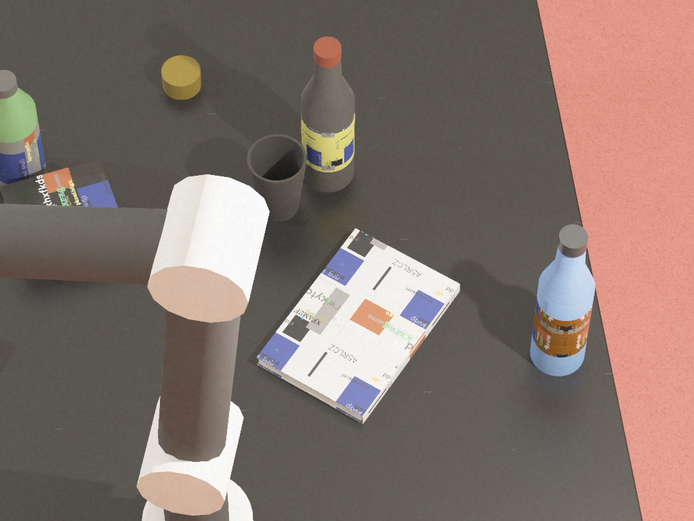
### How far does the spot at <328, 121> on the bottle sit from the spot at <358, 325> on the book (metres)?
0.23 meters.

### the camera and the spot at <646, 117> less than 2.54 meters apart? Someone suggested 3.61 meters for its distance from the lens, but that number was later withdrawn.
No.

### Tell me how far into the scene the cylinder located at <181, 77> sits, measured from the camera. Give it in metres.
2.96 meters.

